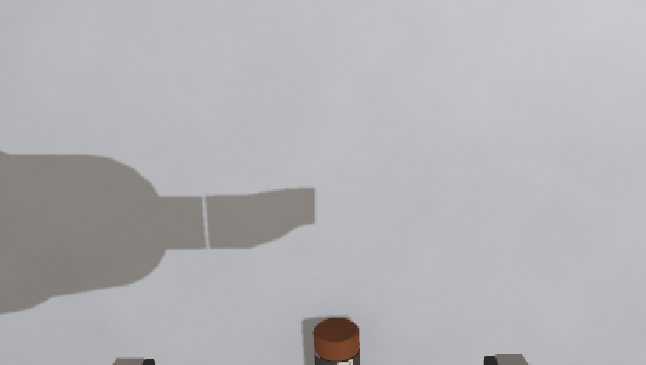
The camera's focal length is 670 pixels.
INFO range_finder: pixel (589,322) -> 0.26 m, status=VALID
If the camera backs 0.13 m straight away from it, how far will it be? Going by the figure you gave, it's 0.39 m.
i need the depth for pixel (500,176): The camera depth at pixel (500,176) is 0.235 m.
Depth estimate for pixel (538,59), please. Pixel (538,59) sits 0.219 m from the camera.
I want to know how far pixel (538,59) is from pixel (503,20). As the crow flies, pixel (538,59) to pixel (503,20) is 0.018 m.
